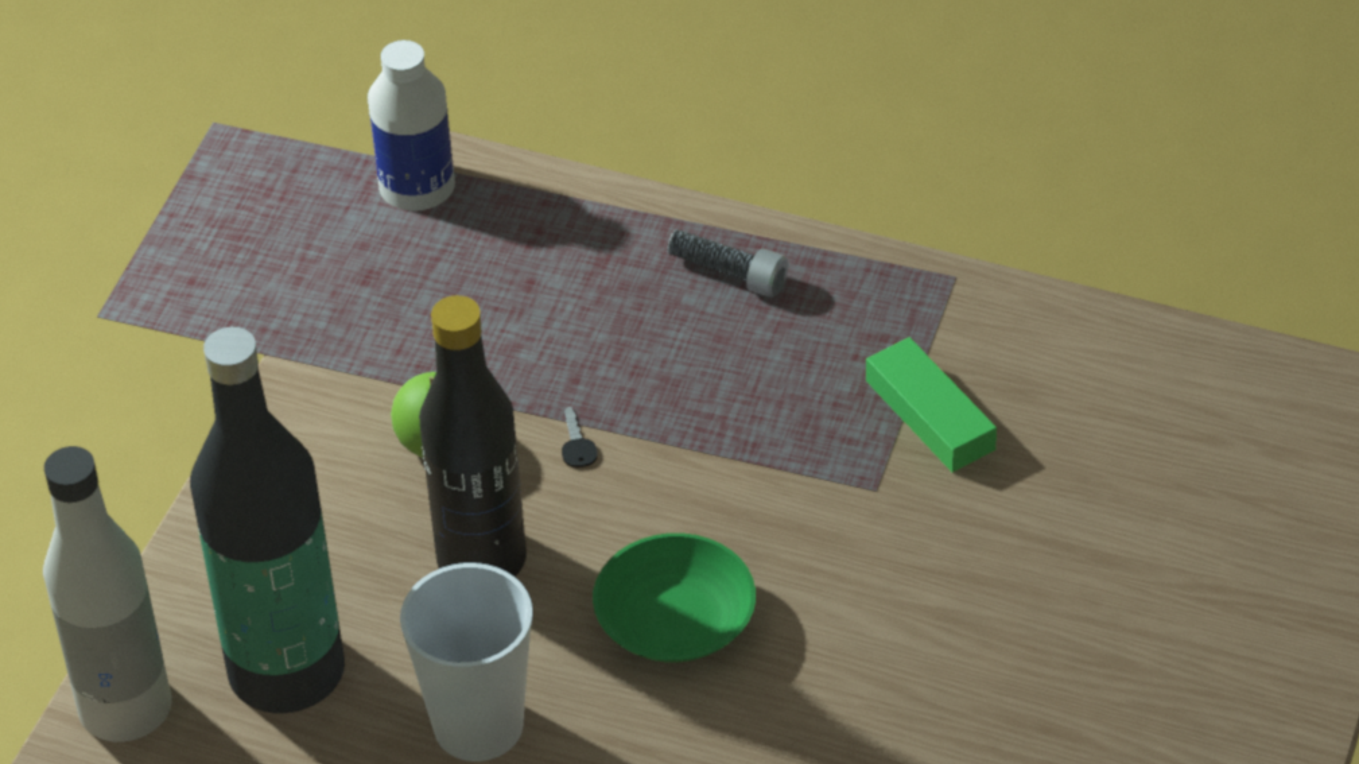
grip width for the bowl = 0.1 m
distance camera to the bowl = 2.28 m
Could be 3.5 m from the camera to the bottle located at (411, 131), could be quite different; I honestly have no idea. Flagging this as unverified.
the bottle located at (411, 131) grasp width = 0.05 m
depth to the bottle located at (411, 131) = 2.49 m
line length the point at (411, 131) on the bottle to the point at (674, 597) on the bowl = 0.42 m
